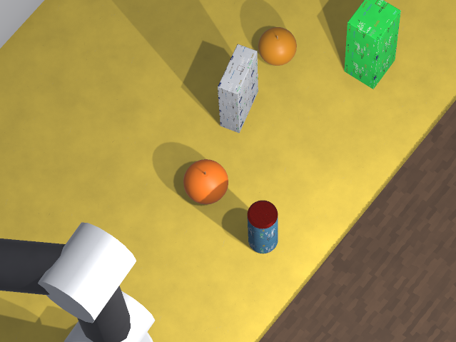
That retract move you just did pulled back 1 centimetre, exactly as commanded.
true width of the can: 5 centimetres
